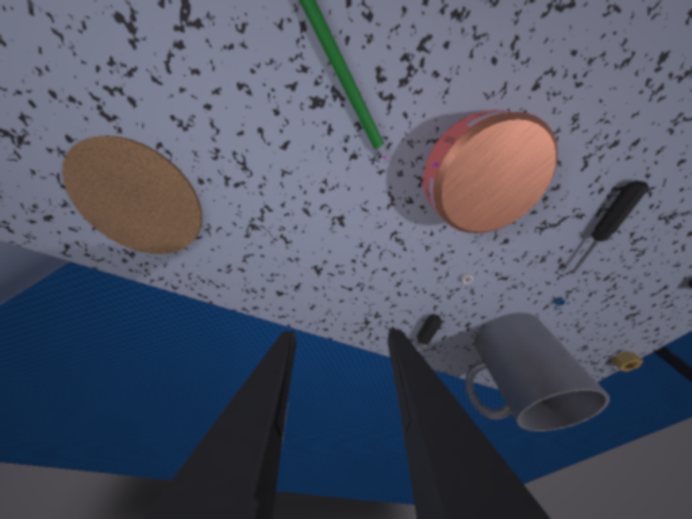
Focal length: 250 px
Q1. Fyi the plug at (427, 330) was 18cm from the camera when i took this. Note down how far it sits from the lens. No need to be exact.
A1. 18cm

